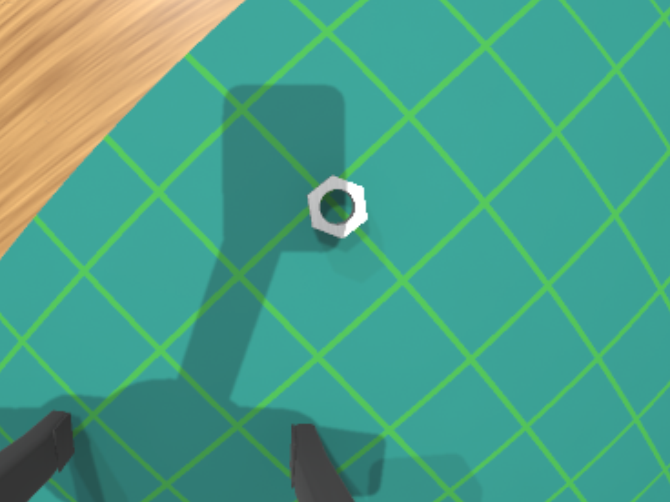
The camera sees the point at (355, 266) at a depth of 163 millimetres.
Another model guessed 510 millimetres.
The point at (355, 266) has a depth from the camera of 163 millimetres.
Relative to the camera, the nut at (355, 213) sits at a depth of 153 millimetres.
